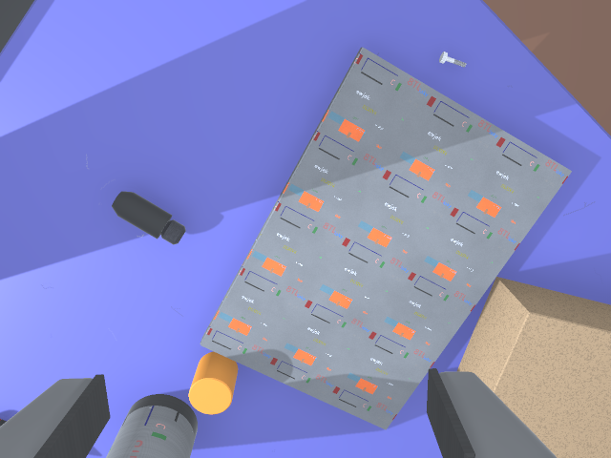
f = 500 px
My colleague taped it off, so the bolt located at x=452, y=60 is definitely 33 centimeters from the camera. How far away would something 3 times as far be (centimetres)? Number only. 99
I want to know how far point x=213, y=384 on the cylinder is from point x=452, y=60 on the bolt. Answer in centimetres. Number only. 28
